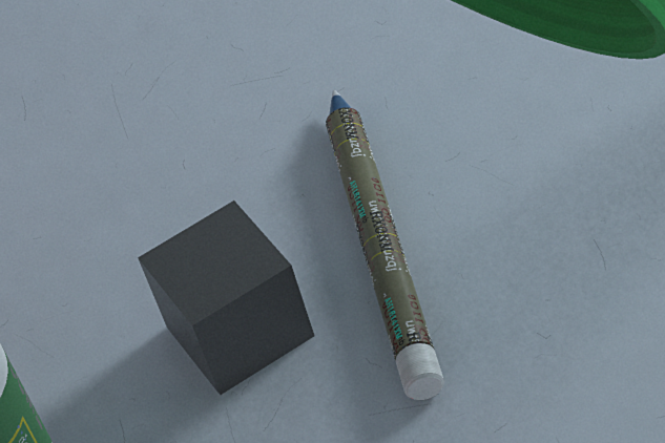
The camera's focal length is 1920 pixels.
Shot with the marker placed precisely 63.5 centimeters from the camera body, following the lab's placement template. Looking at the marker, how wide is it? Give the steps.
Depth: about 63.5 cm, as given
Endpoints: (363, 250), (398, 239)
Size in the image = sqrt((398 - 363)^2 + (250 - 239)^2) = 37 px
Real size = depth * size in the image / focal length = 63.5 * 37 / 1920 = 1.2 cm
